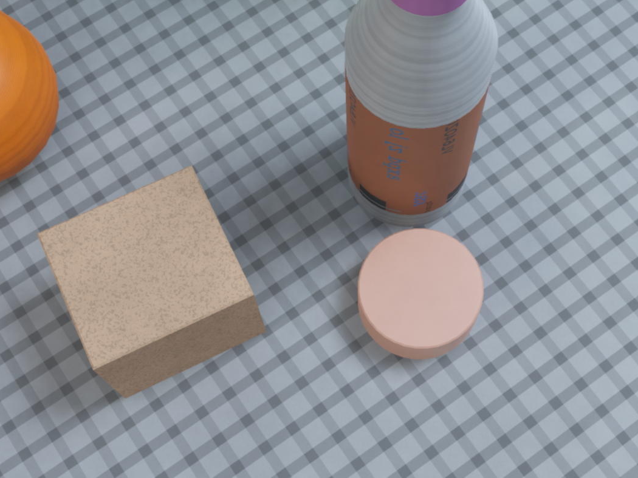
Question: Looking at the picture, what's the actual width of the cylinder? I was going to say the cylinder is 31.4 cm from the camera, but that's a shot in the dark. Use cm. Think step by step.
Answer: Depth ≈ 42.0 cm
Edges: (358, 293), (483, 293)
Apparent size = 483 - 358 = 125 px
Focal length ≈ 1010 px
Physical size = depth * apparent size / focal length = 42.0 * 125 / 1010 = 5.2 cm
